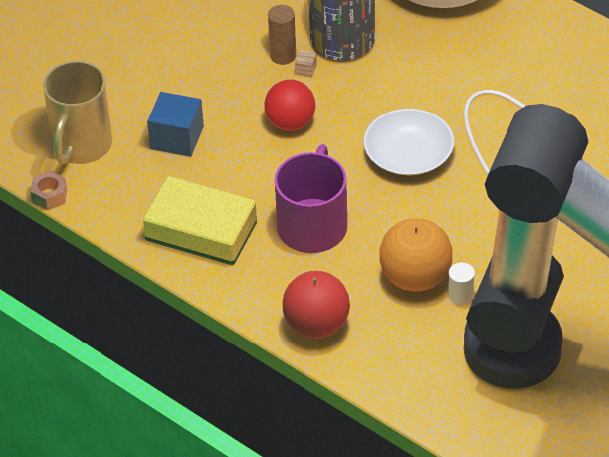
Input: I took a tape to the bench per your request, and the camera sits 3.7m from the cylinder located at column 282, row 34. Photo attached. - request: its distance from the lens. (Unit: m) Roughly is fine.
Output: 3.7m
